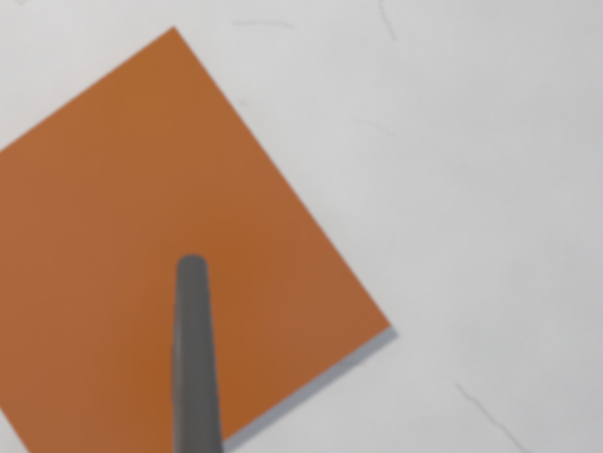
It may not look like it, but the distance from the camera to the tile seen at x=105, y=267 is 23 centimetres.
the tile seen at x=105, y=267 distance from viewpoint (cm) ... 23
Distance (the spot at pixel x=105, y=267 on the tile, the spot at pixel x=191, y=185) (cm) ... 4
